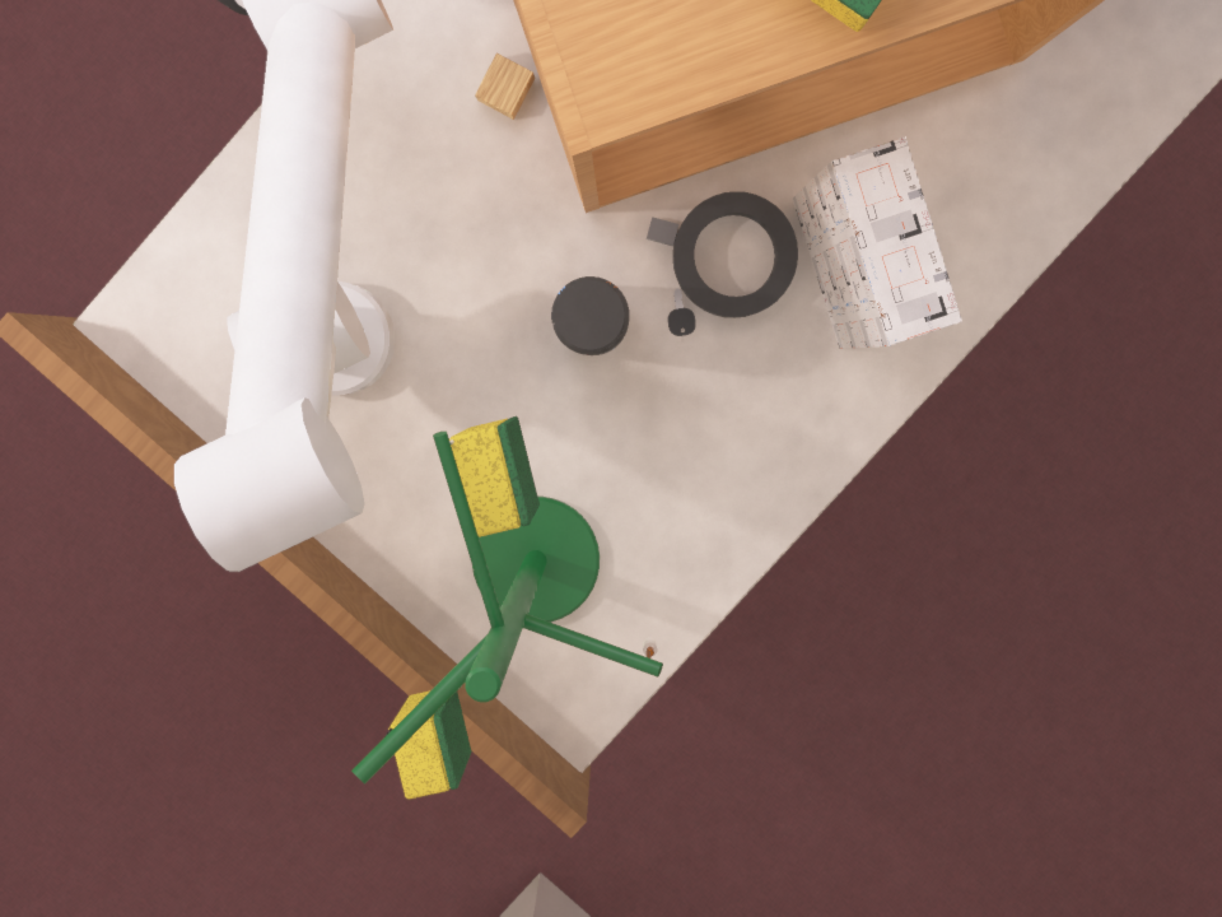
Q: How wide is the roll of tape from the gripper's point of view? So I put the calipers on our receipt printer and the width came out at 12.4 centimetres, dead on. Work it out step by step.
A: Depth ~ 114.5 cm
Edge pixels: (680, 227), (789, 282)
Size in pixels = sqrt((789 - 680)**2 + (282 - 227)**2) = 122 px
Focal length ~ 1260 px
Real size = depth * size in pixels / focal length = 114.5 * 122 / 1260 = 11.1 cm
